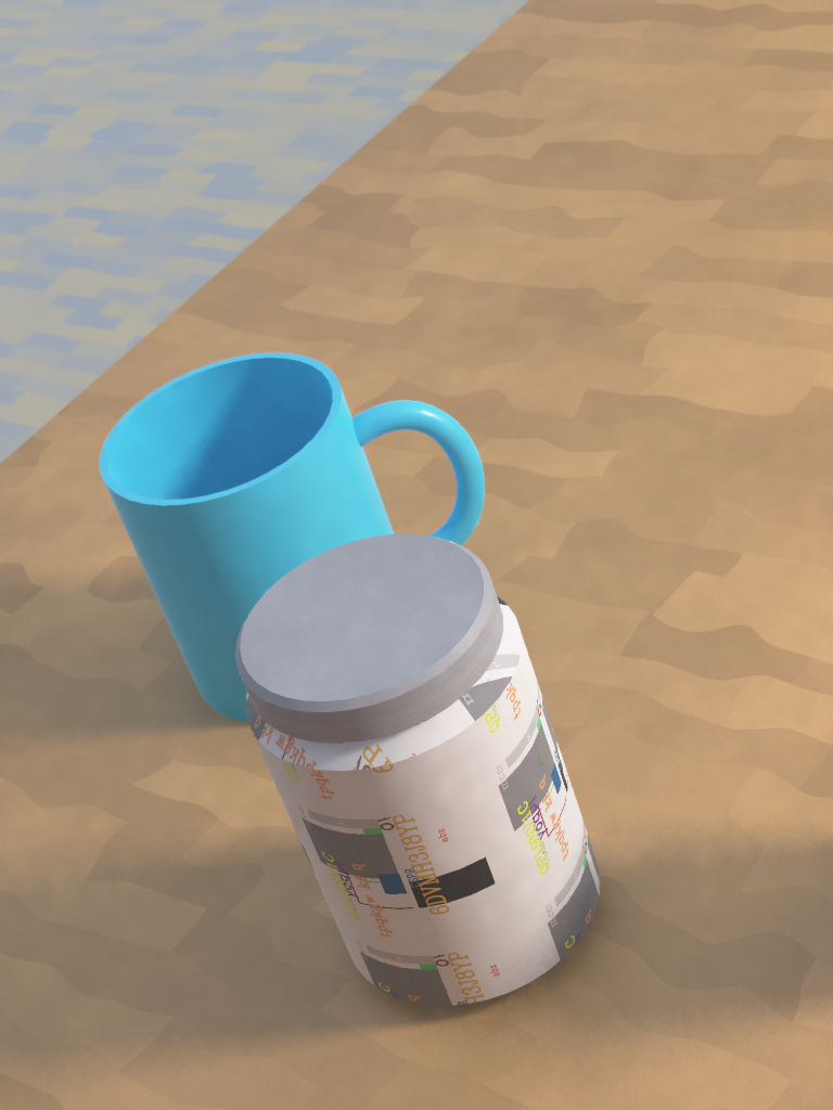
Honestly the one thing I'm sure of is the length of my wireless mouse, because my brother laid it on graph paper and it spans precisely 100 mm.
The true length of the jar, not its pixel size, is 135 mm.
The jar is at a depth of 575 mm.
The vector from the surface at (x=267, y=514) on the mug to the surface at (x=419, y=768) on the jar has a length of 158 mm.
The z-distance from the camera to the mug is 710 mm.
